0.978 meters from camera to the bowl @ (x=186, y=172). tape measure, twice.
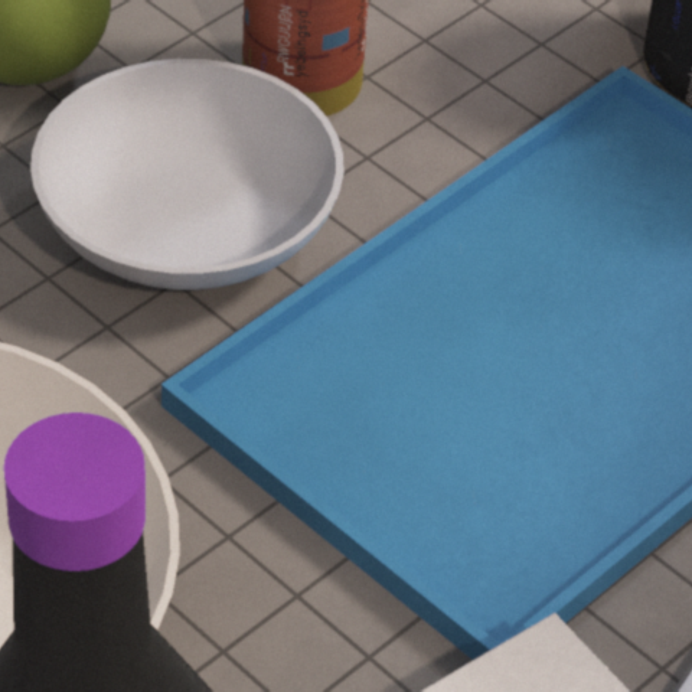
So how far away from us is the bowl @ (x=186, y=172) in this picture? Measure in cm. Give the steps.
Distance: about 97.8 cm (as stated)
So the depth is 97.8 cm.
